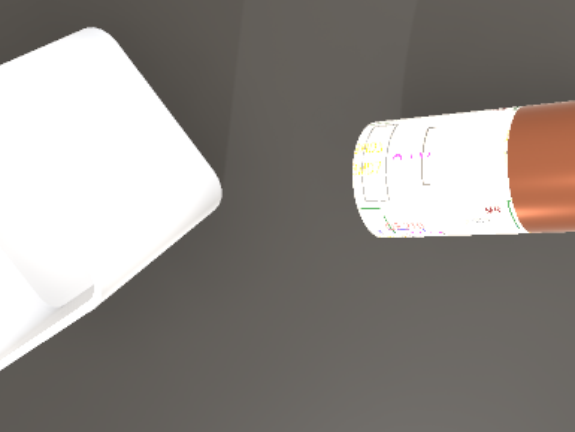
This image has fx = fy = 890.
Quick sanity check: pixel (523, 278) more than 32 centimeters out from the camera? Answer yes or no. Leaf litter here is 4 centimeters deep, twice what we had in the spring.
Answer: No
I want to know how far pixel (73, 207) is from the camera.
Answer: 26.1 centimeters
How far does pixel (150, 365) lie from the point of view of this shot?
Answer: 37.1 centimeters
